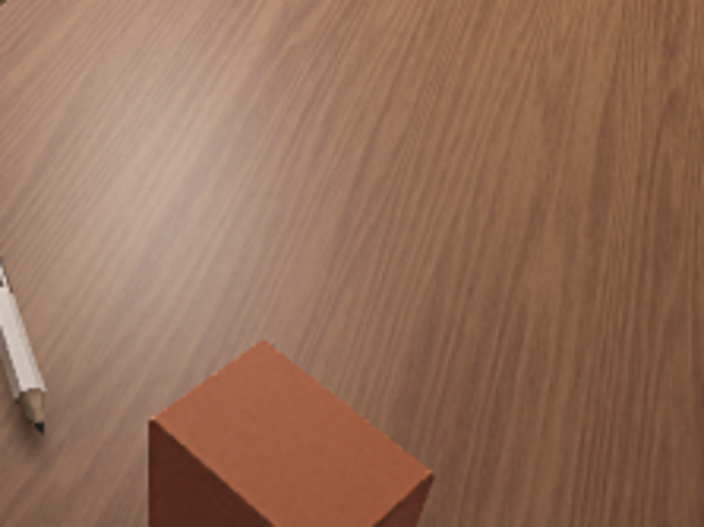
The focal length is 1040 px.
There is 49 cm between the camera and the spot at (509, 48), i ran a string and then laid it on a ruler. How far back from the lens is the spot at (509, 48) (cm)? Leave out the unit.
49
